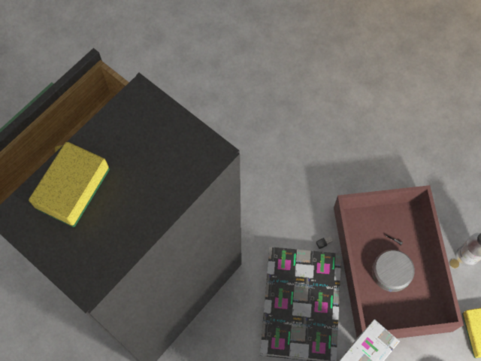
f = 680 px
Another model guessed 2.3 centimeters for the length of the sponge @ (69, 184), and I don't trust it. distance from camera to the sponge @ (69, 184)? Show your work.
Actual span: about 9.7 cm
Endpoints: (50, 215), (88, 152)
Span in the image = sqrt((88 - 50)^2 + (215 - 152)^2) = 74 px
Distance = focal length * actual span / span in the image = 680 * 9.7 / 74 = 89.1 cm
